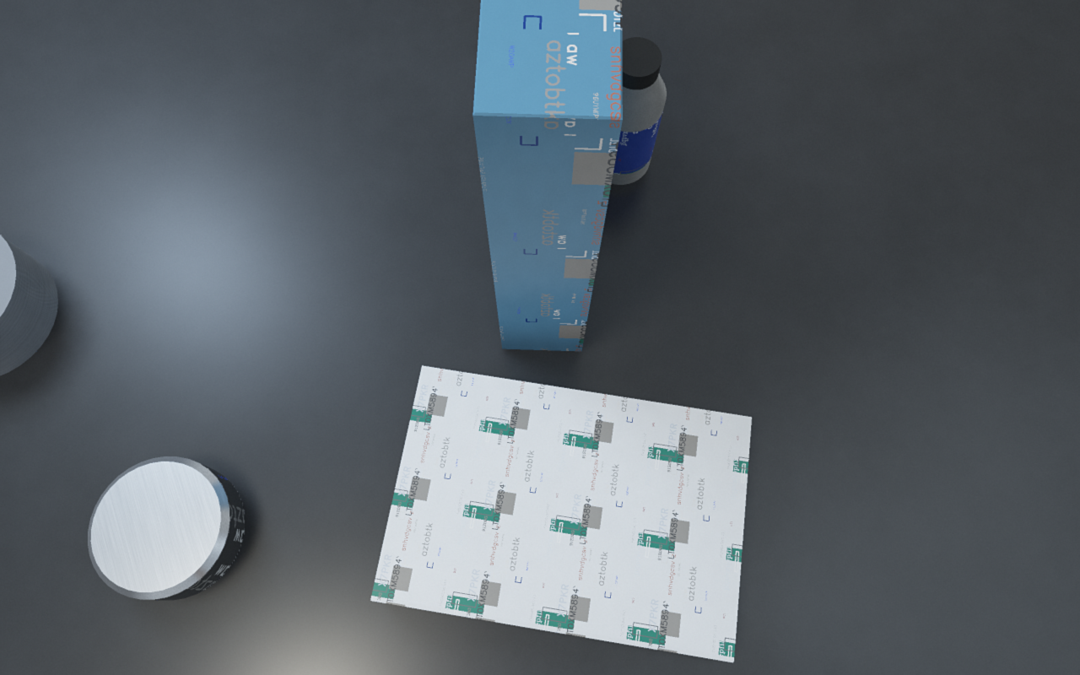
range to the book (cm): 48
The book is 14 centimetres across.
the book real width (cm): 14
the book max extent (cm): 20
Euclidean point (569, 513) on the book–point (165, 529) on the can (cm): 24
